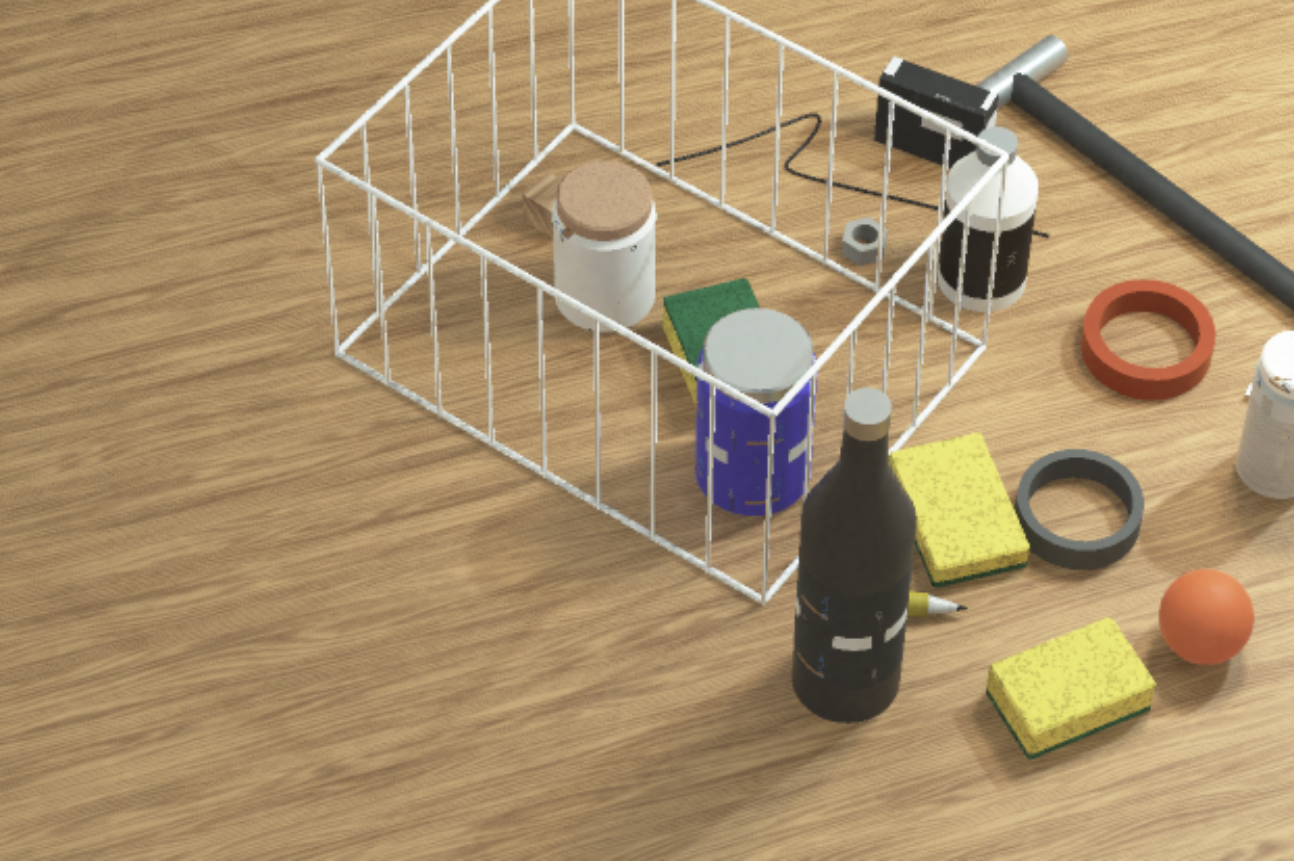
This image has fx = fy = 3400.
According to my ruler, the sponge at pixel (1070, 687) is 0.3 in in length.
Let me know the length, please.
Roughly 0.3 feet. The 0.3 in figure must have the wrong number or unit.
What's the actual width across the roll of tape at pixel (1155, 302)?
Somewhere near 0.3 feet.
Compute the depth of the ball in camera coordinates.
Depth: 7.7 feet.
